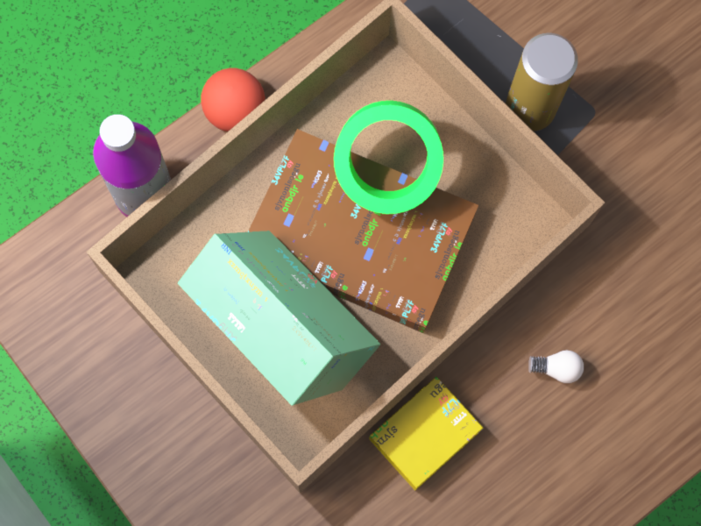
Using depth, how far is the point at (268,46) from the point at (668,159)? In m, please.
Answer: 0.9
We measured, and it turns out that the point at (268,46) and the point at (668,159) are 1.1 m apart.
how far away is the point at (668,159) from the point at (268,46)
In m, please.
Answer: 1.1
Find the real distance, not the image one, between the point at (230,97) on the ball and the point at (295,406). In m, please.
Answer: 0.4
